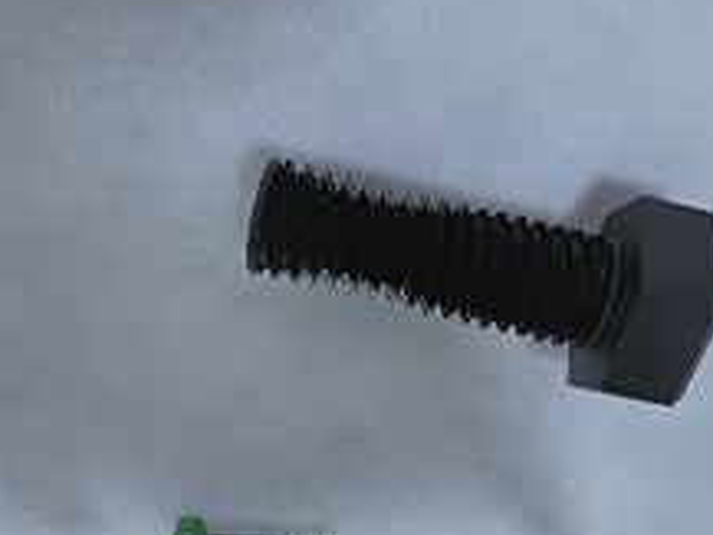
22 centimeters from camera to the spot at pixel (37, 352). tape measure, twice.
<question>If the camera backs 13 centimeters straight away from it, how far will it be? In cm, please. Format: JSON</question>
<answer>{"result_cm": 35}</answer>
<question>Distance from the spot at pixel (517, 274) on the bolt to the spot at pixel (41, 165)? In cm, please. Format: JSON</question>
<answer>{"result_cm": 11.5}</answer>
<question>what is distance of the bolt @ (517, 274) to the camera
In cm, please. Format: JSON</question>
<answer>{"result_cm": 16.4}</answer>
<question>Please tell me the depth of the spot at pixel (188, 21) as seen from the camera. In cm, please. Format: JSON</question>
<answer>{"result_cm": 18.2}</answer>
